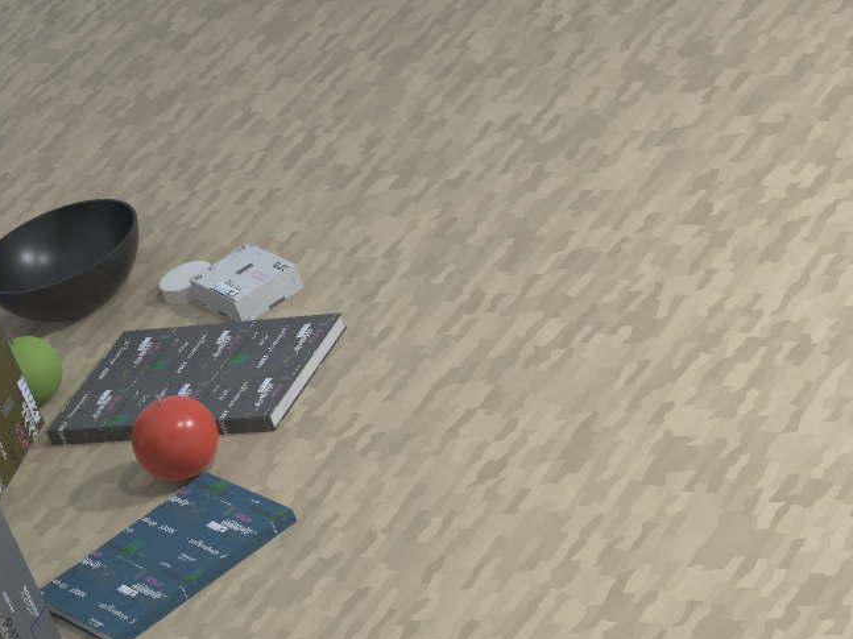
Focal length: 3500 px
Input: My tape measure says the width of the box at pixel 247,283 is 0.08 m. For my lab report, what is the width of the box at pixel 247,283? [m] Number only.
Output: 0.08
